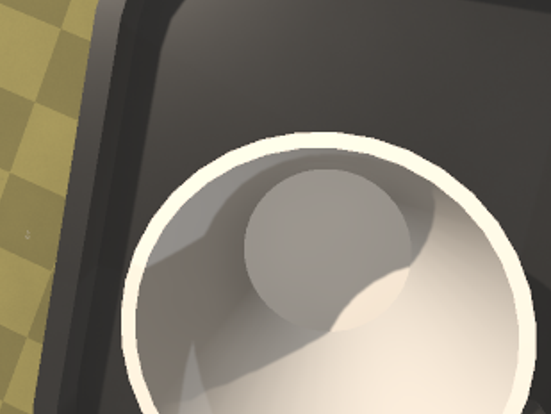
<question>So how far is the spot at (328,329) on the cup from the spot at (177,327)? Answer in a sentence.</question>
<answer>The 3D distance between the spot at (328,329) on the cup and the spot at (177,327) comes to 6.7 centimetres.</answer>
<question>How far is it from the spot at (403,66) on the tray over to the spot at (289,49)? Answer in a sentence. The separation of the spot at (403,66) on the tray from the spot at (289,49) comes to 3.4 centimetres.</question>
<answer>A string stretched from the spot at (403,66) on the tray to the spot at (289,49) would measure 3.4 centimetres.</answer>
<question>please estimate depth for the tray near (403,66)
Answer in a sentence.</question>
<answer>The range from the camera to the tray near (403,66) is 20.7 centimetres.</answer>
